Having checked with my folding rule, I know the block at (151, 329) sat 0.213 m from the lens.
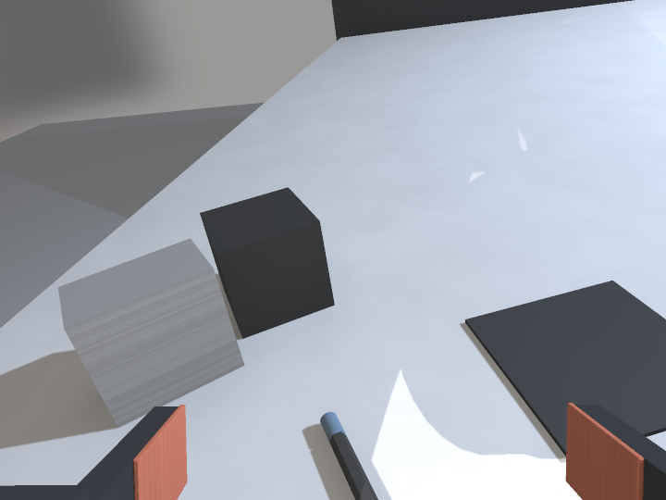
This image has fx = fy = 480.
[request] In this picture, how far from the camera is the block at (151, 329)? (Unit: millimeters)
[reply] 213
